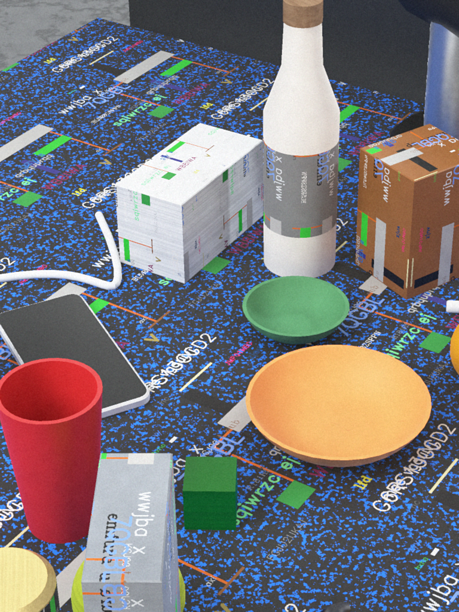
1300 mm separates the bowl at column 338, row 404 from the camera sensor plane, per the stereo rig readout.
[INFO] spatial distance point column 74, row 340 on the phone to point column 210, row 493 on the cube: 293 mm
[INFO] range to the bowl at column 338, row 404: 1300 mm
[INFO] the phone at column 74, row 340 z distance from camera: 1381 mm
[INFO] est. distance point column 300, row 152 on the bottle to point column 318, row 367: 226 mm
